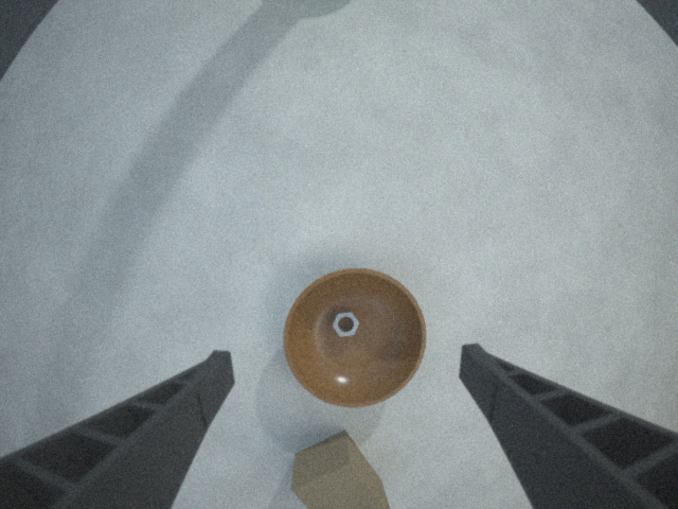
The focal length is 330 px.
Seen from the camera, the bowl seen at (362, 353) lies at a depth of 23.2cm.
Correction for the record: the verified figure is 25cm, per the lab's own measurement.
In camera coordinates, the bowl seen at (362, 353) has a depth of 25cm.
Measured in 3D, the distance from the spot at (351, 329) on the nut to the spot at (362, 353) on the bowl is 2.4cm.
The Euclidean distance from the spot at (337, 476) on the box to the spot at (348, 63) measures 33cm.
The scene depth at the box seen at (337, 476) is 19.6cm.
